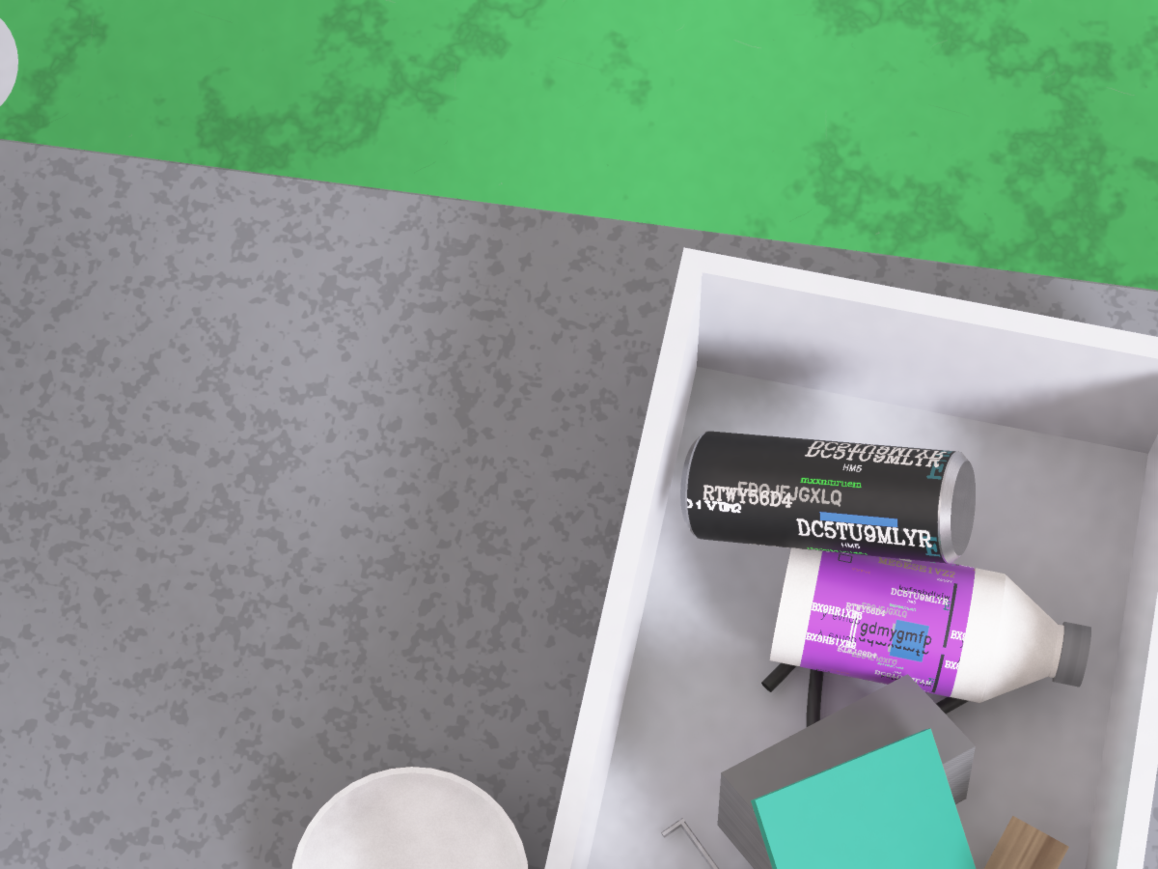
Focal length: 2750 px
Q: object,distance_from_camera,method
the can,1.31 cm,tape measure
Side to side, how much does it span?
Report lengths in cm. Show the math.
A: 1.31 cm can't be right, so I'll go by the picture.
Depth ≈ 130.9 cm
Opposite edges: (822, 551), (833, 441)
Size in pixels = √((833 − 822)² + (551 − 441)²) = 111 px
Actual size = depth × size in pixels / focal length = 130.9 × 111 / 2750 = 5.3 cm
